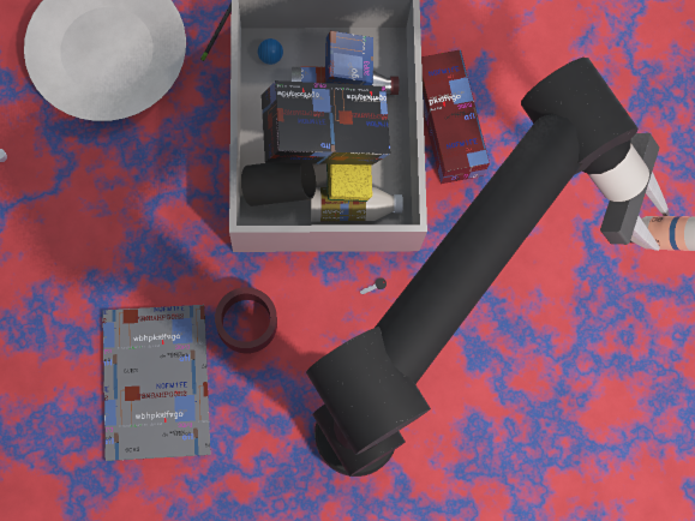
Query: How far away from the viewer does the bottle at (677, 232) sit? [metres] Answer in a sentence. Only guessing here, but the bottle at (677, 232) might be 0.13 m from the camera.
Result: The range from the camera to the bottle at (677, 232) is 1.61 m.
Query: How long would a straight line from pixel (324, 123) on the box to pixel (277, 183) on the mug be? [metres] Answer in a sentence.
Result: Pixel (324, 123) on the box and pixel (277, 183) on the mug are 0.13 m apart.
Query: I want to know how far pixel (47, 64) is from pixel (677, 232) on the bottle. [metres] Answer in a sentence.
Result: The Euclidean distance from pixel (677, 232) on the bottle to pixel (47, 64) measures 1.05 m.
